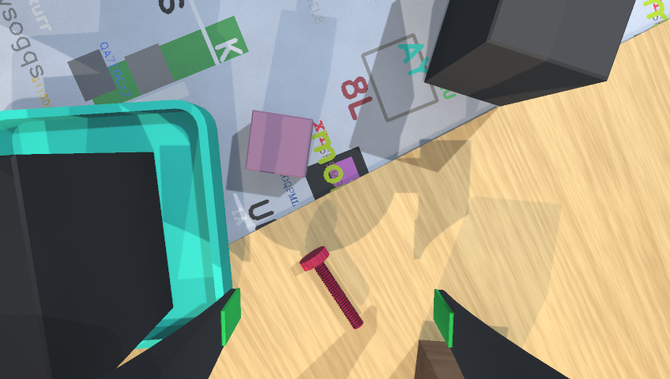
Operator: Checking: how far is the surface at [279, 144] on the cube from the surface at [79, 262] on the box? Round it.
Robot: Just about 0.08 metres.
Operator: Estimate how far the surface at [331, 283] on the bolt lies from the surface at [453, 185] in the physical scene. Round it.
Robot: It's about 0.08 metres.
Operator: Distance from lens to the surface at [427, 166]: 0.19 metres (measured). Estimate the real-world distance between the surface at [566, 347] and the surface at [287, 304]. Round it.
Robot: Straight line: 0.15 metres.
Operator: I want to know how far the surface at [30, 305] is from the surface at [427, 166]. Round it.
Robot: 0.16 metres
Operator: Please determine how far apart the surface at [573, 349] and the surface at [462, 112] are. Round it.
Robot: 0.14 metres
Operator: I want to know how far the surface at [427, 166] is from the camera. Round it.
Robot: The camera is 0.19 metres from the surface at [427, 166].
